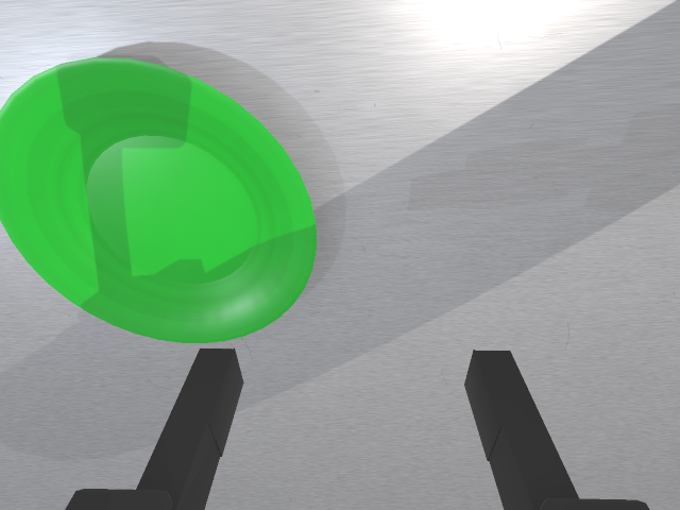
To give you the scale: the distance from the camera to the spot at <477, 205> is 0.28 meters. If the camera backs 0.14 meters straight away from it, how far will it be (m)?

0.42 meters.

